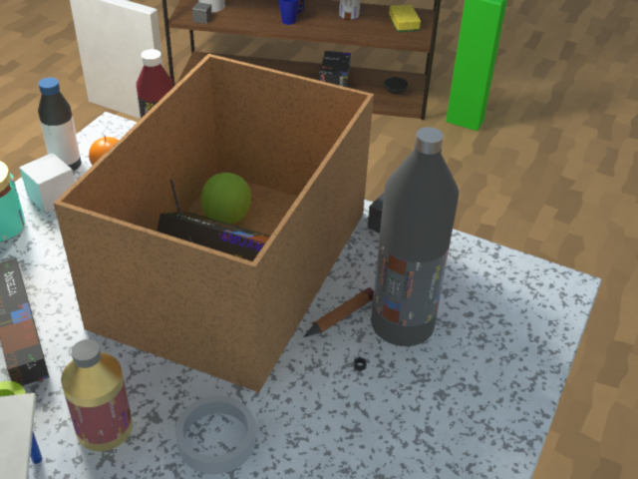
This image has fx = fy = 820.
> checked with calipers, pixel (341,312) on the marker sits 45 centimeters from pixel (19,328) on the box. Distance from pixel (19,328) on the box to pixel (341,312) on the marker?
45 centimeters.
